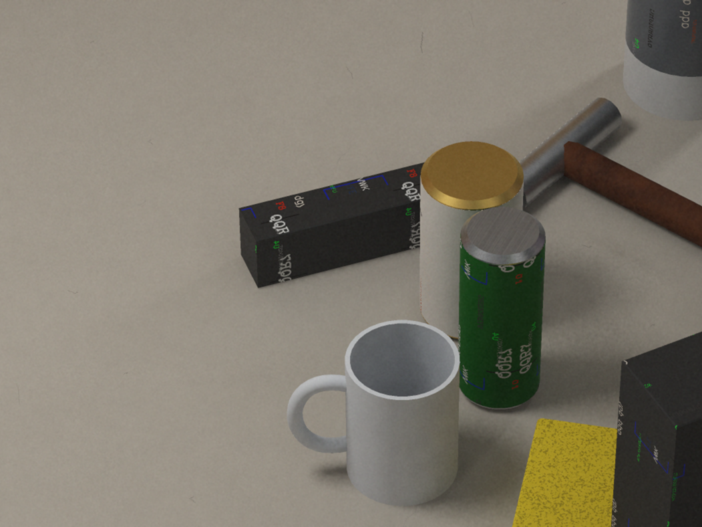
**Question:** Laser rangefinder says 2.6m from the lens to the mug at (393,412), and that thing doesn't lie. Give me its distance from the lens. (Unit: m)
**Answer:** 2.6 m from the camera.

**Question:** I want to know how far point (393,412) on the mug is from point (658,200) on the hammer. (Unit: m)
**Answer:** It comes to 0.42 m.

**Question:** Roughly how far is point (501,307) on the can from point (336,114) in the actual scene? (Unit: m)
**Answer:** It comes to 0.44 m.

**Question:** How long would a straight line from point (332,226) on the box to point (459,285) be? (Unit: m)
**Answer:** Straight line: 0.2 m.

